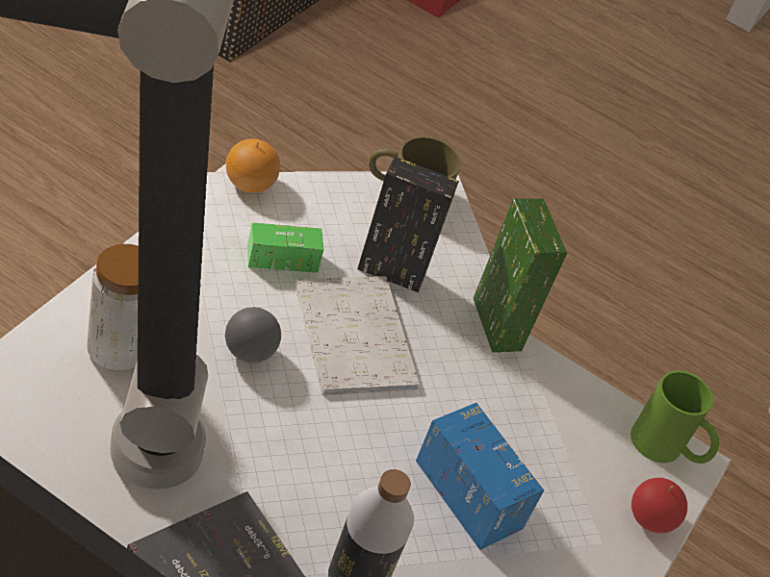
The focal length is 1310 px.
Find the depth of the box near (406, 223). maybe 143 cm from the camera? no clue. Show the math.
Actual size ~ 8.5 cm
Edge pixels: (374, 213), (439, 236)
Size in pixels = sqrt((439 - 374)**2 + (236 - 213)**2) = 69 px
Distance from the camera = focal length * actual size / size in pixels = 1310 * 8.5 / 69 = 161.4 cm
